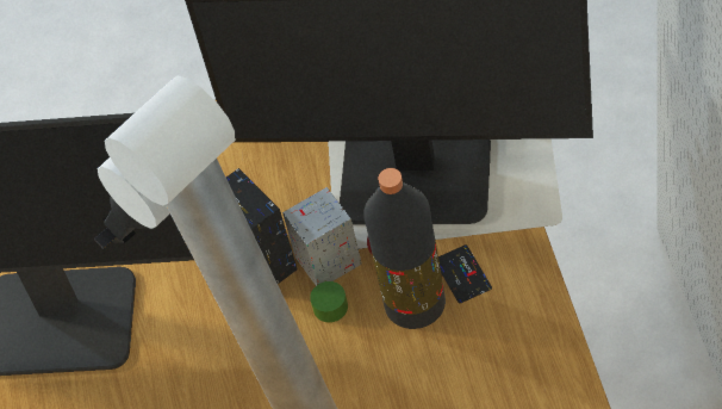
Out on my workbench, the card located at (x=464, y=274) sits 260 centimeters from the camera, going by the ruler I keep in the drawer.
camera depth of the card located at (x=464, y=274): 260 centimeters
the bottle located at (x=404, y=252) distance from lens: 241 centimeters
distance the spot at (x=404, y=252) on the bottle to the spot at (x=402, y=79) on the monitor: 25 centimeters
